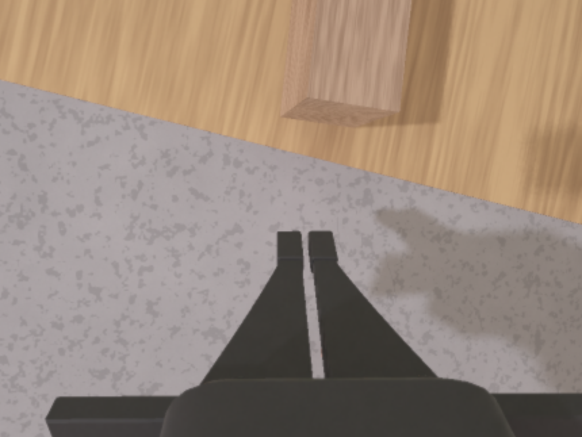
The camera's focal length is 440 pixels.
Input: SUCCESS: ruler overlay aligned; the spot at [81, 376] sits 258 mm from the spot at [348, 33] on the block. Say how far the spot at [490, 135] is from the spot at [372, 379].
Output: Roughly 285 mm
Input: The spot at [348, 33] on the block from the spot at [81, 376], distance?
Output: 258 mm
